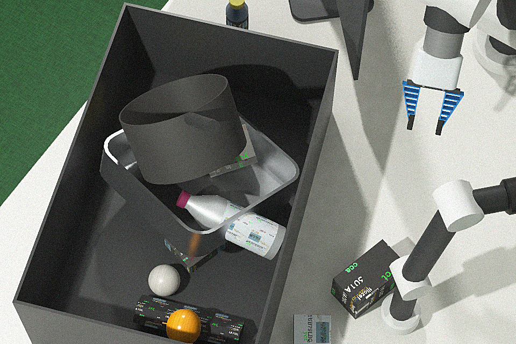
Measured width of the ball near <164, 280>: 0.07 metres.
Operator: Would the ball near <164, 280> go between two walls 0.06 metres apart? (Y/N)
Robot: N.
